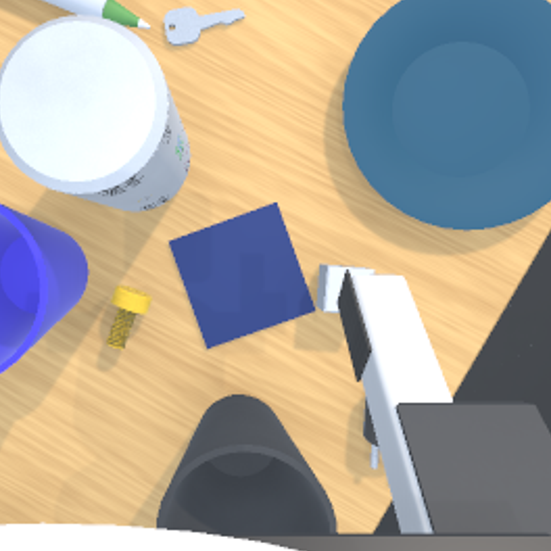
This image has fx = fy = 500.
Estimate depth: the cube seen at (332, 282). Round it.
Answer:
Approximately 28 cm
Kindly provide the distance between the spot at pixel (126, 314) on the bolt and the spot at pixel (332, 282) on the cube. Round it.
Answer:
Approximately 12 cm
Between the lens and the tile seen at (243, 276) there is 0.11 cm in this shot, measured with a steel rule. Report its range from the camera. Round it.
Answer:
About 30 cm, going by the photo. Is 0.11 cm a typo?
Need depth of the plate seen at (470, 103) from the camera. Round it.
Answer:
Approximately 30 cm
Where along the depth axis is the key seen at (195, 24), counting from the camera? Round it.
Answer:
Approximately 29 cm
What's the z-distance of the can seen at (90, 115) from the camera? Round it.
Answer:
Approximately 17 cm
